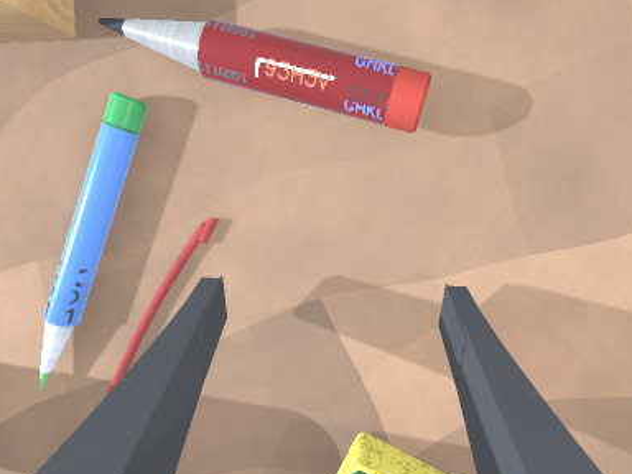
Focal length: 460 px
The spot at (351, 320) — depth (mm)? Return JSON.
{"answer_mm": 159}

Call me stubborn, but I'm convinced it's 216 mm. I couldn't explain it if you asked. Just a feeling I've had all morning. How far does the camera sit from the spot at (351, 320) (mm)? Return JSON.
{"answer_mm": 159}

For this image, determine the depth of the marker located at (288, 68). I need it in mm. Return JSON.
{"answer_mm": 138}

